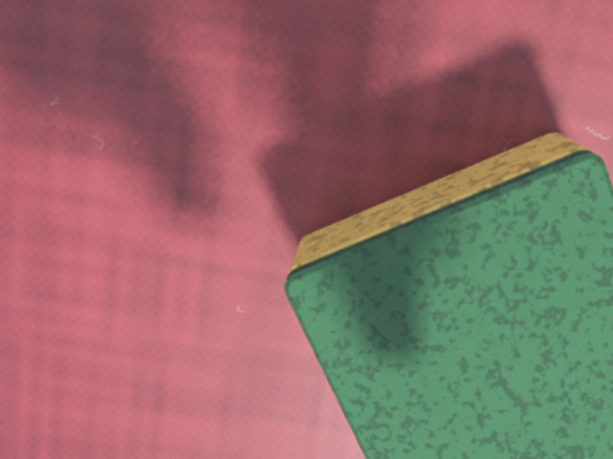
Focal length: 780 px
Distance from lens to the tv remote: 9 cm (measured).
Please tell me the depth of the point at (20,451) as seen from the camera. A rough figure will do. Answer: 20 cm
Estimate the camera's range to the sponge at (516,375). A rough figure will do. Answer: 15 cm
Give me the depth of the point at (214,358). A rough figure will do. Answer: 19 cm
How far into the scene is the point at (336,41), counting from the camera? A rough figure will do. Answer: 17 cm
